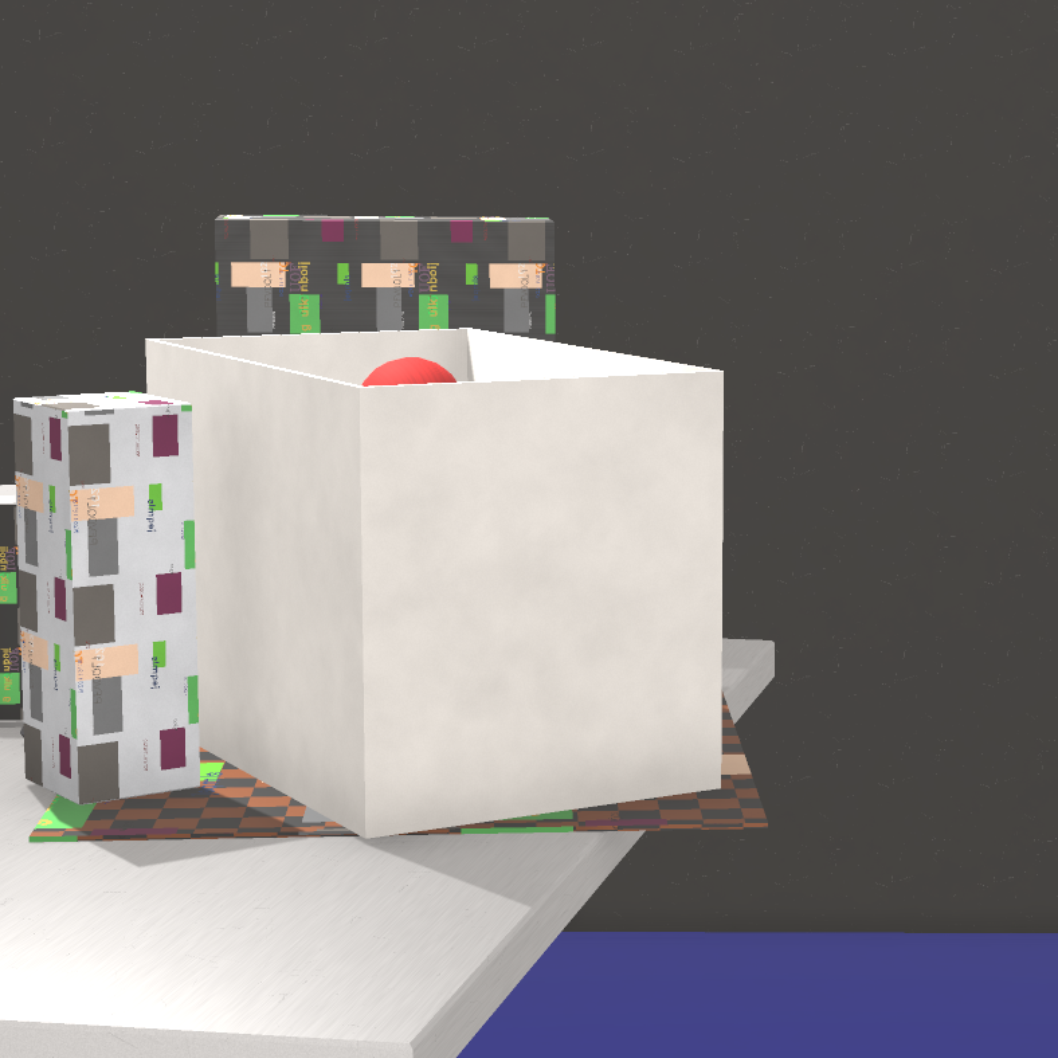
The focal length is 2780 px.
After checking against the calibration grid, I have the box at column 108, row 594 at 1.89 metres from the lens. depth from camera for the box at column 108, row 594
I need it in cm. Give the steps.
Distance from the camera = 189.0 cm (as stated)
No estimate is needed, so the answer is 189.0 cm.
